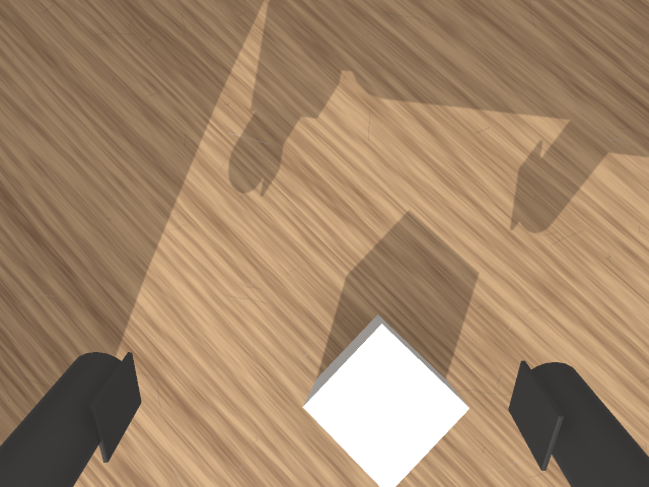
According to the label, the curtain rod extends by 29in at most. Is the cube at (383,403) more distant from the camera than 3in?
Yes
